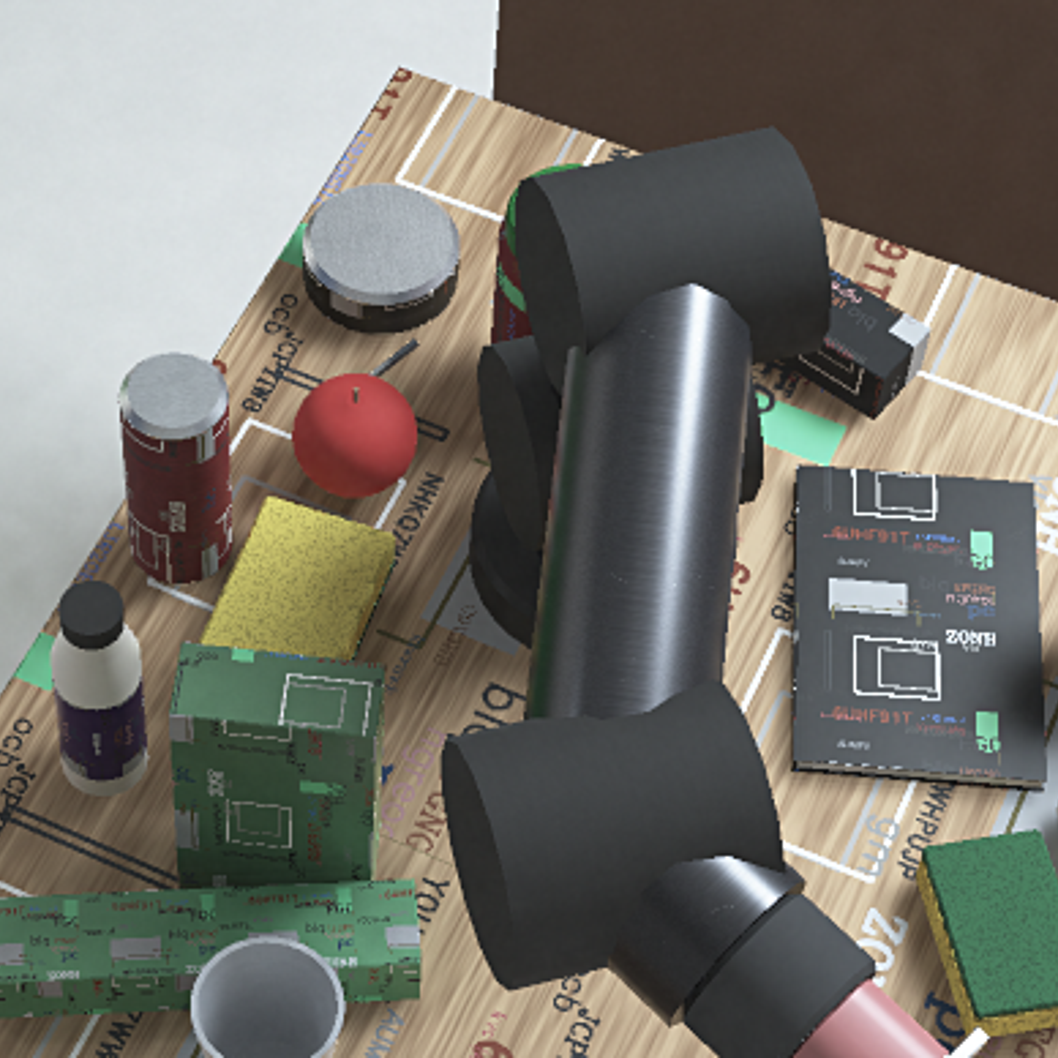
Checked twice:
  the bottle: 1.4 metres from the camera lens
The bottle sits 1.4 metres from the camera.
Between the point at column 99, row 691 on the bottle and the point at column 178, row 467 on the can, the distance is 0.1 metres.
